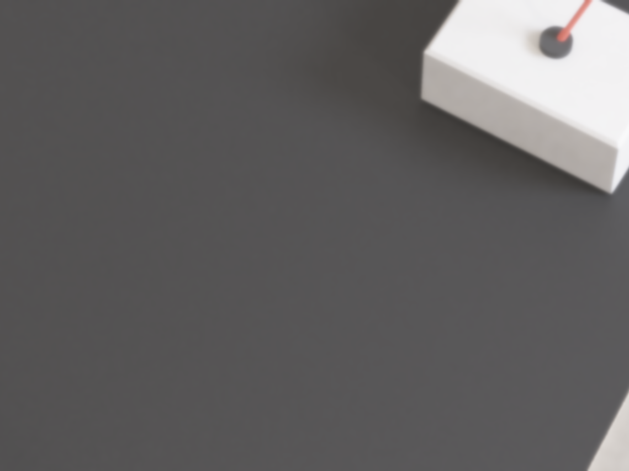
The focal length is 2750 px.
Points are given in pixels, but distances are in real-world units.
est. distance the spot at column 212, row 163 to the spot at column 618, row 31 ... 20 centimetres
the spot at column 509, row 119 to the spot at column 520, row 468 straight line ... 17 centimetres
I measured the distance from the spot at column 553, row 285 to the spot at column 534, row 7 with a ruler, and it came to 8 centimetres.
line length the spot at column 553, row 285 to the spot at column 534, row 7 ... 8 centimetres
